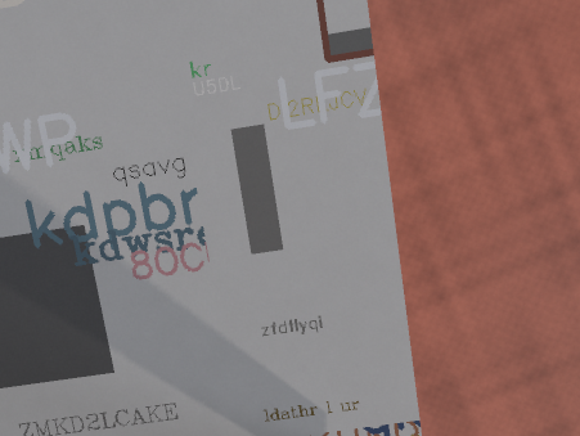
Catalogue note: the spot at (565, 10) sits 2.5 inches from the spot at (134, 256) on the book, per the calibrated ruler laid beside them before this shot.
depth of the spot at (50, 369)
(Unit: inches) 3.4 inches from the camera.
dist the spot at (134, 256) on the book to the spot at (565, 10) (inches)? Straight line: 2.5 inches.
